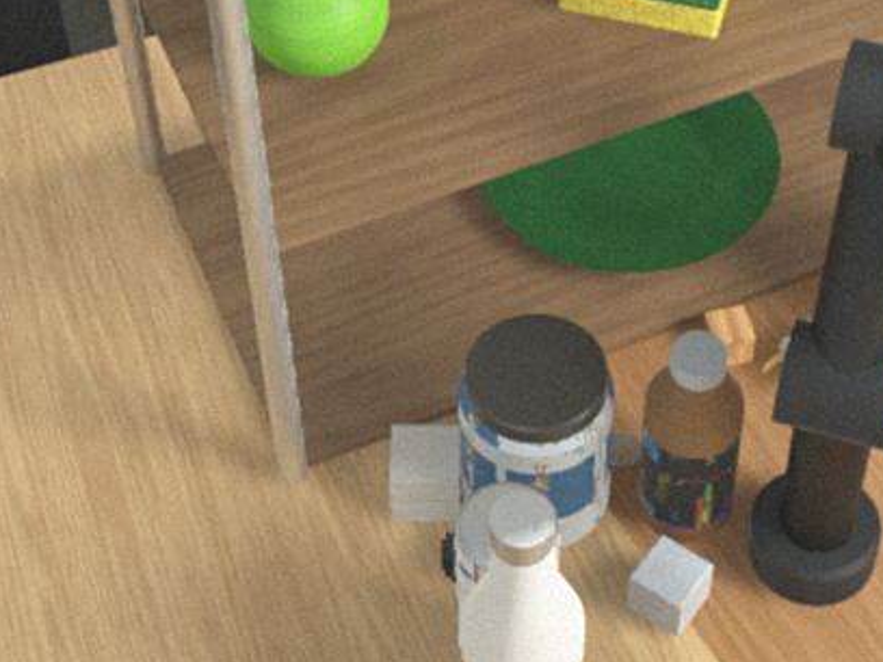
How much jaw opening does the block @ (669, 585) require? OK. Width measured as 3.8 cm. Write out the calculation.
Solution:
Actual span = 3.8 cm (given)
So the width is 3.8 cm.
